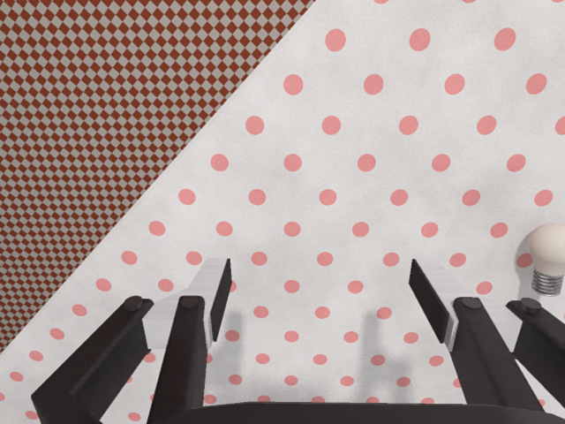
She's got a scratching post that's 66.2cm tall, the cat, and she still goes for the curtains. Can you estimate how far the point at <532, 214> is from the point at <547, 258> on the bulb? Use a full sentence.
Going straight from the point at <547, 258> on the bulb to the point at <532, 214> covers 2.2cm.
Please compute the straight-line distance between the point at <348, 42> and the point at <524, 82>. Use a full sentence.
Taking depth into account, the point at <348, 42> and the point at <524, 82> are 7.6cm apart.
